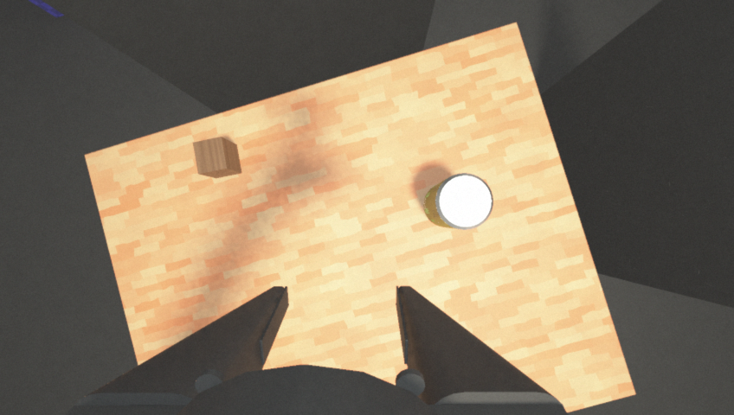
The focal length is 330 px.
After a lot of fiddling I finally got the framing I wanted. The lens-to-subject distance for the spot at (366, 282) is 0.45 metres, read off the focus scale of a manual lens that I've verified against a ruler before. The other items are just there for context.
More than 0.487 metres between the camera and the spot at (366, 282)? No
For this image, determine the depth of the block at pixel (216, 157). It's 0.418 metres away.
